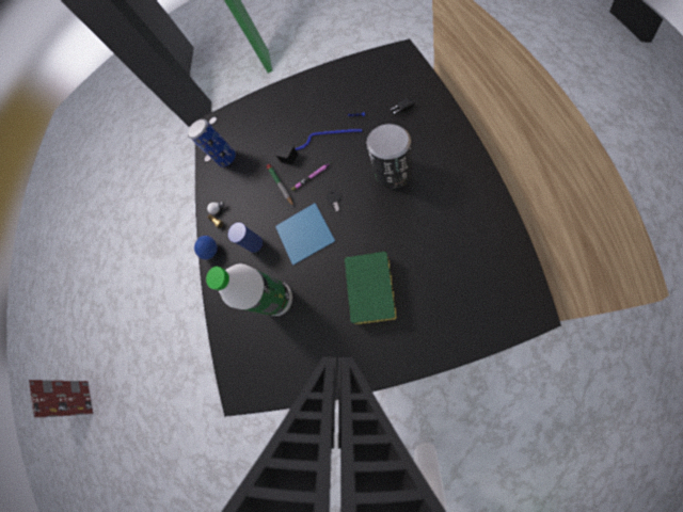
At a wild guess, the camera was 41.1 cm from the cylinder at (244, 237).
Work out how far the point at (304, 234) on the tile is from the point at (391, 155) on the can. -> 22.5 cm
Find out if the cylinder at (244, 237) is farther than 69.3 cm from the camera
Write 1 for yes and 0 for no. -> 0
